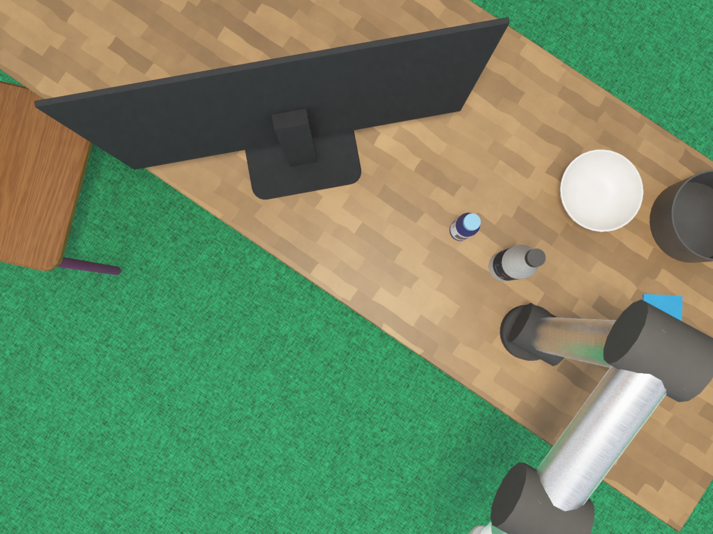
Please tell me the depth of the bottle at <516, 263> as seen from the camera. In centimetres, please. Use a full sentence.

The depth of the bottle at <516, 263> is 112.6 centimeters.

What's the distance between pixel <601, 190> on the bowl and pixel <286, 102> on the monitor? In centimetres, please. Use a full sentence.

Pixel <601, 190> on the bowl and pixel <286, 102> on the monitor are 67.9 centimeters apart.

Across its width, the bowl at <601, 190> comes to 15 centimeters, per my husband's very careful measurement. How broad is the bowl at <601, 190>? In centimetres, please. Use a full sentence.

In reality, the bowl at <601, 190> is 15 centimeters wide.

